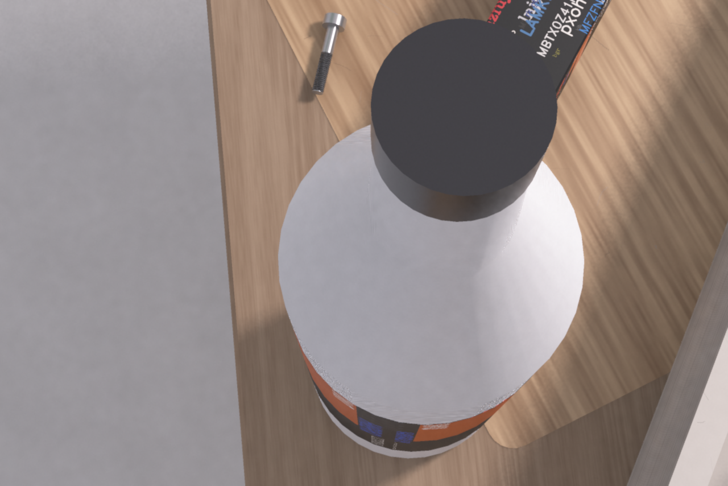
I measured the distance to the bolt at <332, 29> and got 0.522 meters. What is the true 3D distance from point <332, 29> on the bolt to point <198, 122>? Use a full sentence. From point <332, 29> on the bolt to point <198, 122> it is 0.919 meters.
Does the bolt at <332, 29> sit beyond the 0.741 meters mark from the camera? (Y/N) N
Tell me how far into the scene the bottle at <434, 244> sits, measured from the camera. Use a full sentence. The camera sees the bottle at <434, 244> at a depth of 0.237 meters.
